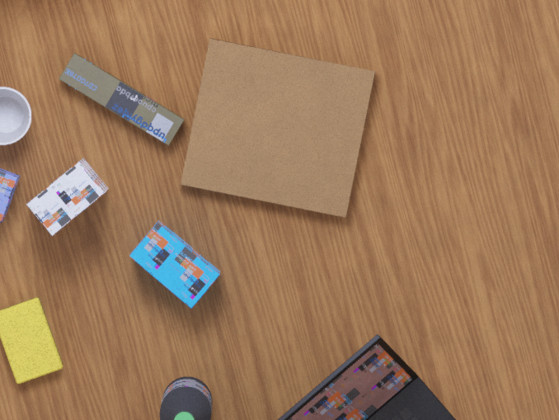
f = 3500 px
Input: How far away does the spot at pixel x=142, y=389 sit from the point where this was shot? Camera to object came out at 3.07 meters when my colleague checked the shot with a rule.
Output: 3.07 meters
